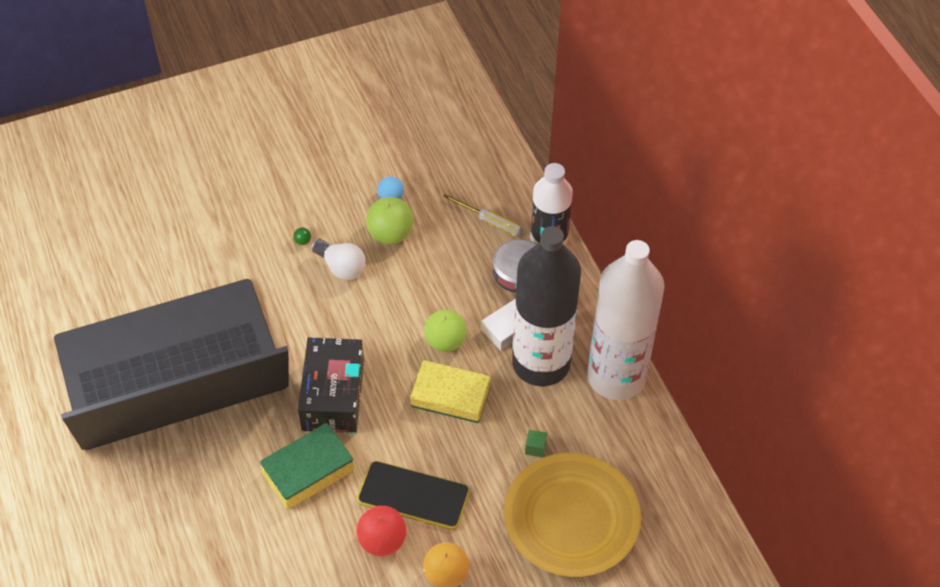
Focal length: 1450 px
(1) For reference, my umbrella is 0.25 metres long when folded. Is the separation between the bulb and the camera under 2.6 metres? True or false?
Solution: true
